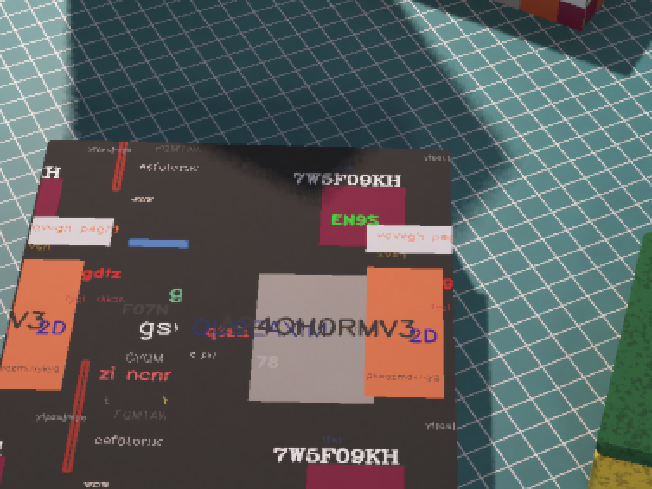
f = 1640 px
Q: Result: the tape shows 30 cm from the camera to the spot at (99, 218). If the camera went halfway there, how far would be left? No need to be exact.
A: 15 cm.
